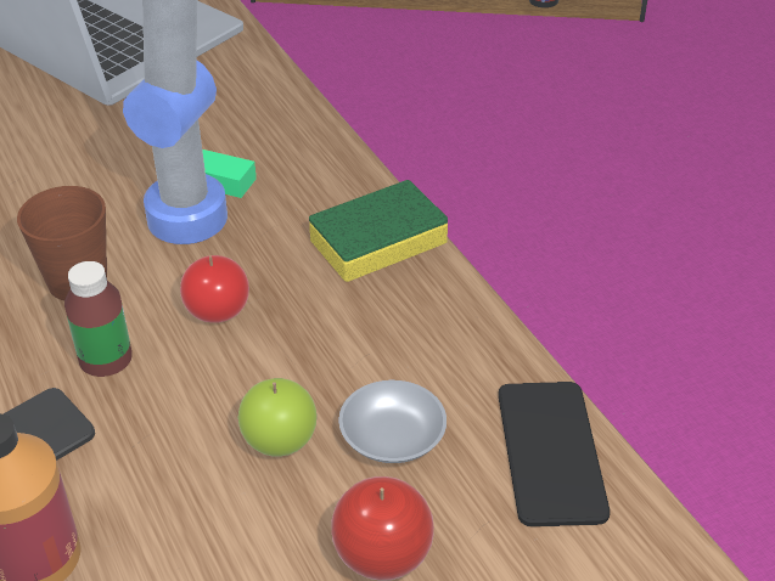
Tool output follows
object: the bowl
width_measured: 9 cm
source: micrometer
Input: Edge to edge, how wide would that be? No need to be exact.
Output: 9 cm
